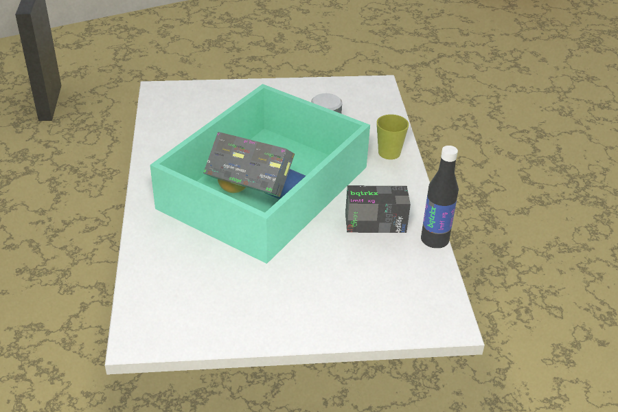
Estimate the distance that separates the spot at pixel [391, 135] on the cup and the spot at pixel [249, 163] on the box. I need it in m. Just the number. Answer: 0.37
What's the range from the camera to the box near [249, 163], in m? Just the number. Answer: 1.71
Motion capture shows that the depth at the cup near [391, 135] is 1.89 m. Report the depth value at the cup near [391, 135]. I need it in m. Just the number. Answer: 1.89
